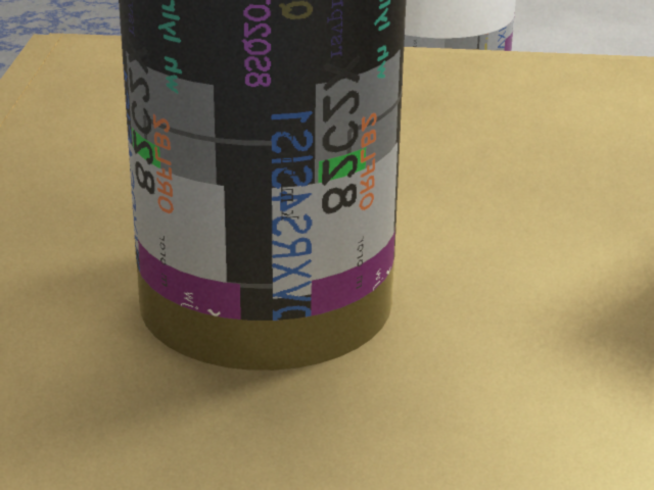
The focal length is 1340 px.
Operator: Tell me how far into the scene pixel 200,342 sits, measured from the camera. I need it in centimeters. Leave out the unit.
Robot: 33.7
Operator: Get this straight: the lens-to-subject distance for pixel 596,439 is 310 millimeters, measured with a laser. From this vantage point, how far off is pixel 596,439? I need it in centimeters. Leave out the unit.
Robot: 31
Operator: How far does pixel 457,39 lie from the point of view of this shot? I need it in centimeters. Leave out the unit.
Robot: 60.1
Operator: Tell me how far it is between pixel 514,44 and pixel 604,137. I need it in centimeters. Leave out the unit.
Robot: 56.1
